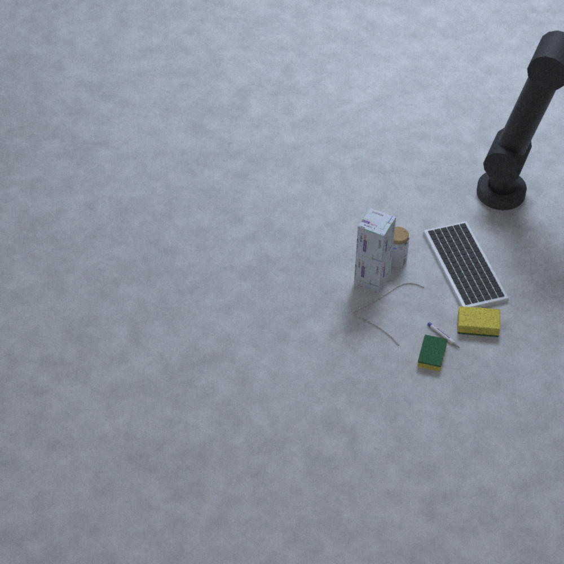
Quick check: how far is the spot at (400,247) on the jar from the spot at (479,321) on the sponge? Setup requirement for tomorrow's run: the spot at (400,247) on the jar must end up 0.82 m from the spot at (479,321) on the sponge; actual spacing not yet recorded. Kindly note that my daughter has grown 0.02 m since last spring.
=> about 0.3 m
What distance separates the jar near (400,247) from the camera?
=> about 3.56 m
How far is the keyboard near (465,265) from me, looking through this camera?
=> about 3.61 m
